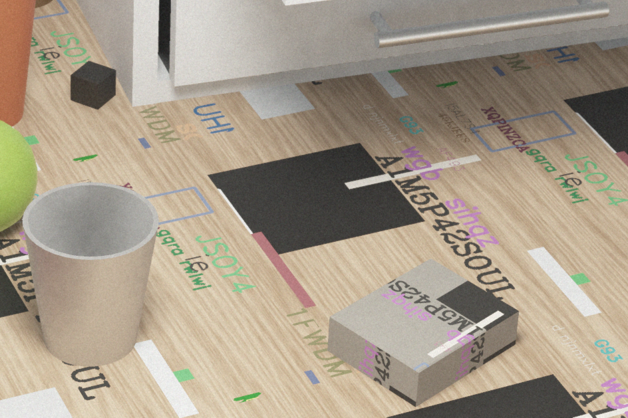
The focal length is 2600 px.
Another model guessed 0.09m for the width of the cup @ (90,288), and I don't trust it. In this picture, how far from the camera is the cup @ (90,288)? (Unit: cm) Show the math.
Actual size ~ 6.8 cm
Edges: (29, 262), (146, 284)
Apparent size = sqrt((146 - 29)**2 + (284 - 262)**2) = 119 px
Depth = focal length * actual size / apparent size = 2600 * 6.8 / 119 = 148.6 cm
